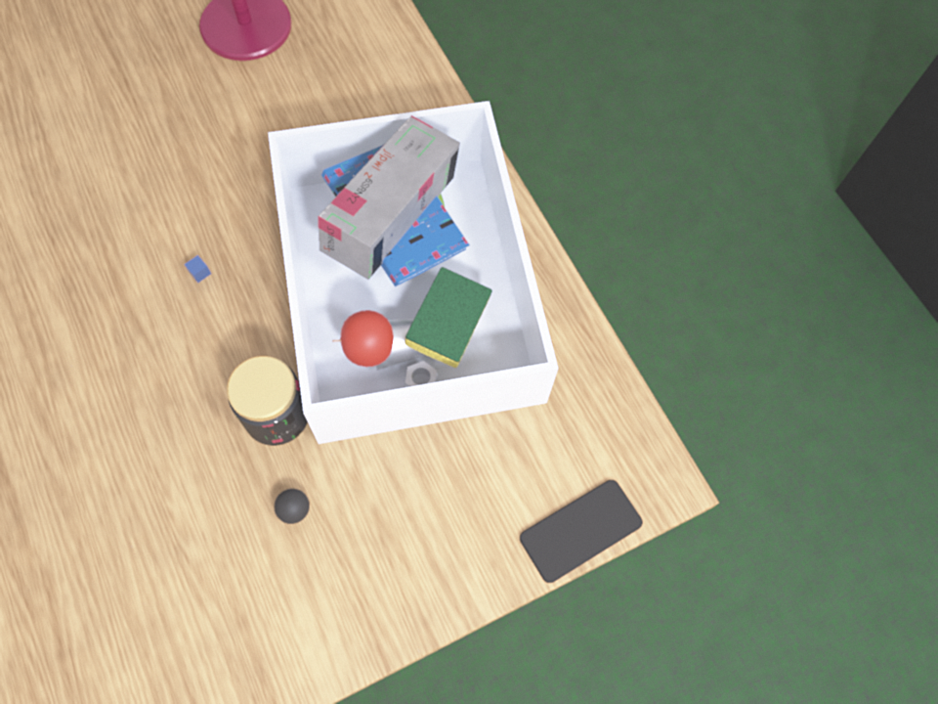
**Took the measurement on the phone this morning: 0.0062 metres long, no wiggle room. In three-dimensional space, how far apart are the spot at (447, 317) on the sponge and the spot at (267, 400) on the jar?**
0.245 metres

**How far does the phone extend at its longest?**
0.0062 metres can't be right. It looks like about 0.143 metres.

